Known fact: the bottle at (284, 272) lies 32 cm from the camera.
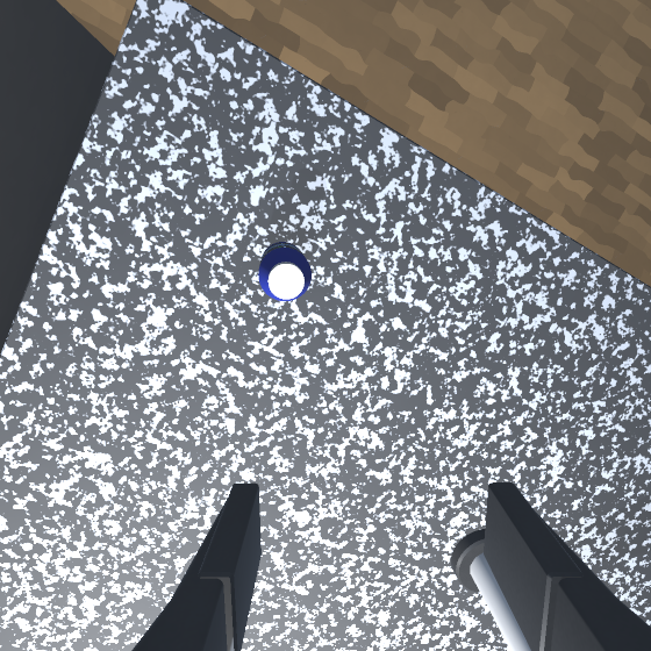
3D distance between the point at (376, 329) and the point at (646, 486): 41 cm
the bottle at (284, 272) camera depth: 32 cm
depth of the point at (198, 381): 44 cm
